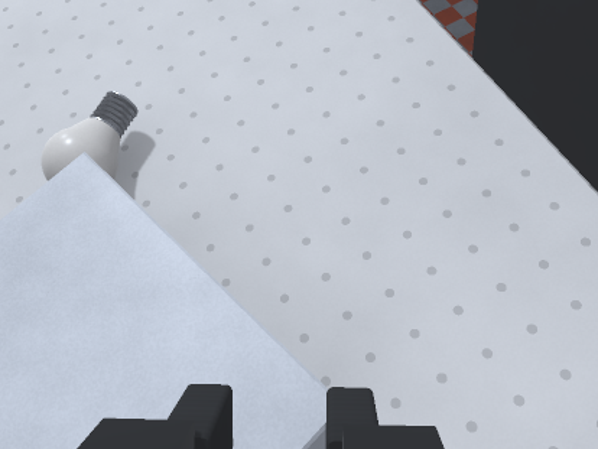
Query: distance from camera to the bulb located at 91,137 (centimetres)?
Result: Close to 20.6 cm.
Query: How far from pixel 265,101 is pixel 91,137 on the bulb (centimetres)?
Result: ~6.8 cm
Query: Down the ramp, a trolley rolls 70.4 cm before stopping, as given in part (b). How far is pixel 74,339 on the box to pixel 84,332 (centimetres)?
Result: Around 0.3 cm.
